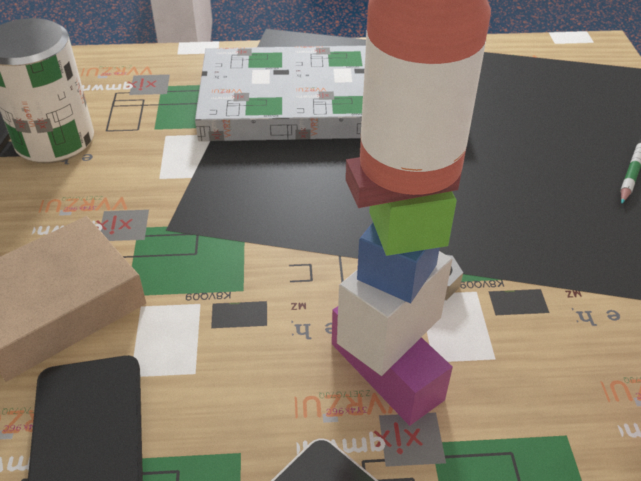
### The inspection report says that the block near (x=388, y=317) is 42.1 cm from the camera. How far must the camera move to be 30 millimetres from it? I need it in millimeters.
391 millimetres

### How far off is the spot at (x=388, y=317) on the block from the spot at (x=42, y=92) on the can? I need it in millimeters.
380 millimetres

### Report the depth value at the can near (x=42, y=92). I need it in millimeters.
619 millimetres

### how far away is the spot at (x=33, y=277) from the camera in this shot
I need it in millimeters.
528 millimetres

